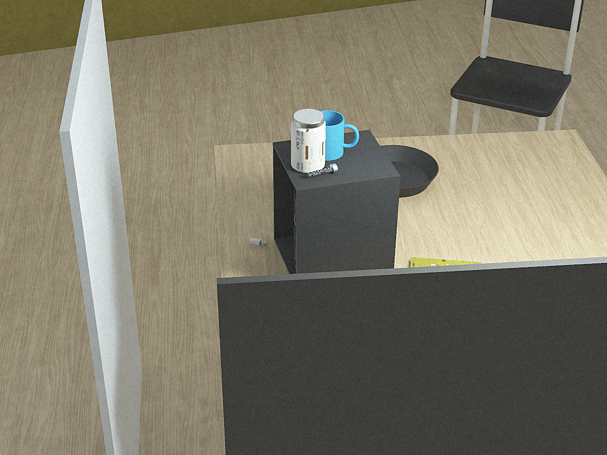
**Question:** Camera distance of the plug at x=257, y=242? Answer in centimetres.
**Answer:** 267 cm

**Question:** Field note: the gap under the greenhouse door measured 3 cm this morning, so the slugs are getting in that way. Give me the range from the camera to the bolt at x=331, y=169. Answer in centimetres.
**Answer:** 240 cm

